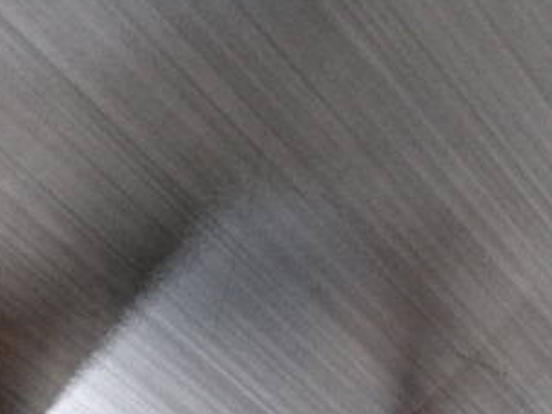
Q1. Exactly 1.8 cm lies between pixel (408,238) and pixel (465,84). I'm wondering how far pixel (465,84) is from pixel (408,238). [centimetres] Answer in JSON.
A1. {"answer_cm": 1.8}

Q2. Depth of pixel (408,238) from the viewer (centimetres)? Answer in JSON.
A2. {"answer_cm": 7.8}

